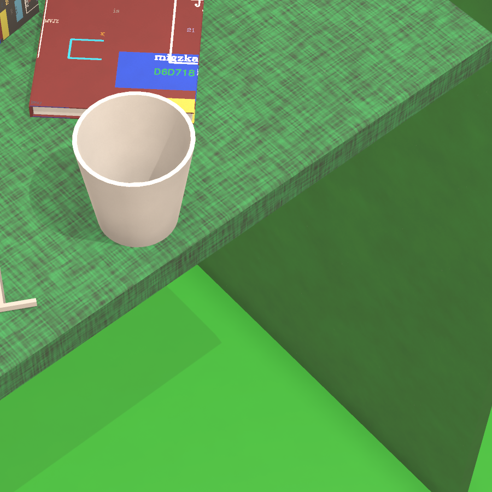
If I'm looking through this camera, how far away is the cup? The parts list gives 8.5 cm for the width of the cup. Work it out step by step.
Physical size = 8.5 cm (given)
Edges: (75, 155), (186, 180)
Size in pixels = sqrt((186 - 75)^2 + (180 - 155)^2) = 114 px
Focal length: about 1650 px
Depth = focal length * physical size / size in pixels = 1650 * 8.5 / 114 = 123.0 cm
